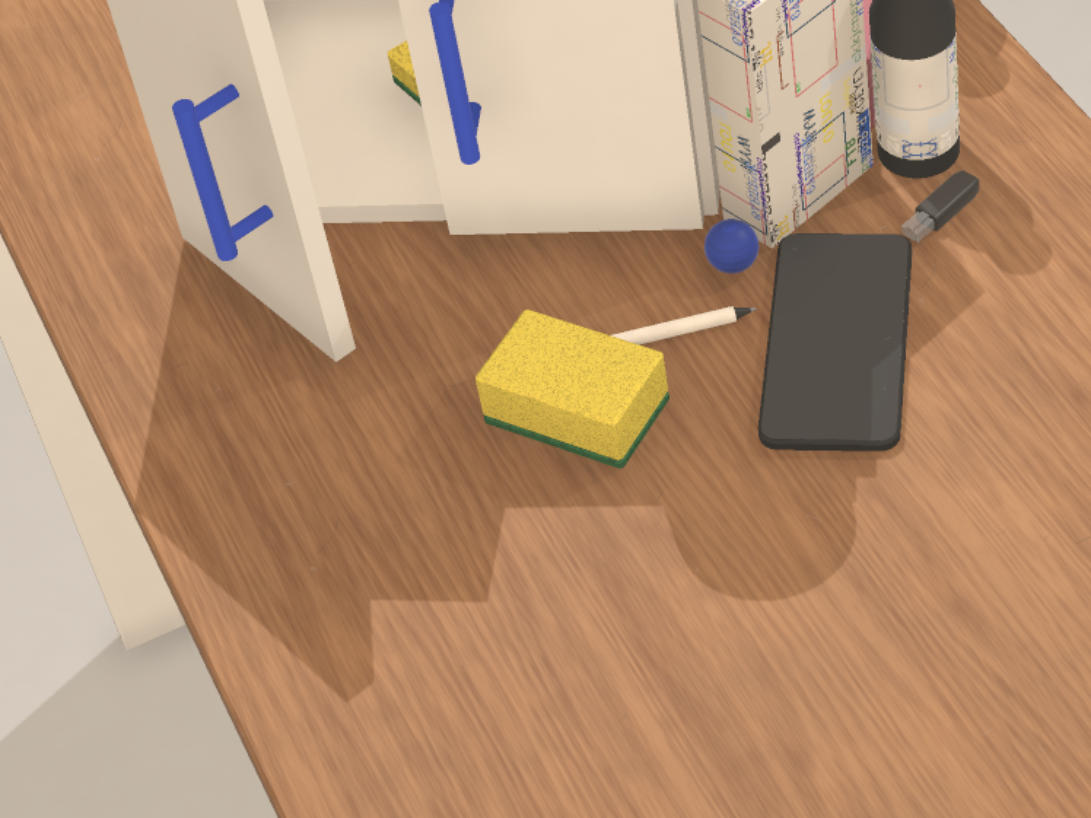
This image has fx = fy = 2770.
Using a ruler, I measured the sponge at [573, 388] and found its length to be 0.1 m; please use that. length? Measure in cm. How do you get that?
Actual size ≈ 10.0 cm (from the question)
So the length is 10.0 cm.
